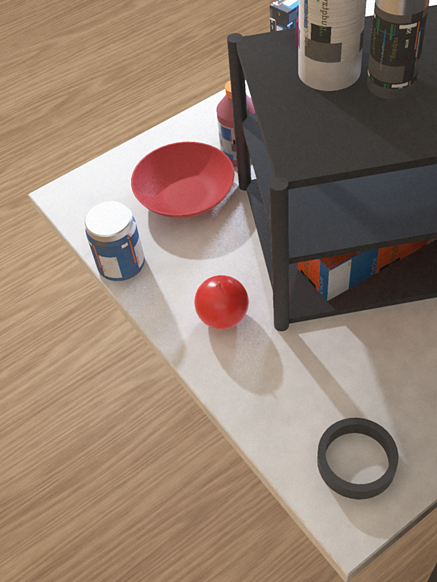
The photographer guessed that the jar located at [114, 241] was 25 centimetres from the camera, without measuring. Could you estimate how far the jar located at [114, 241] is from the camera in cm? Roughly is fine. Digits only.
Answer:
102
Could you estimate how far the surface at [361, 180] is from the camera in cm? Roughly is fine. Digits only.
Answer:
98
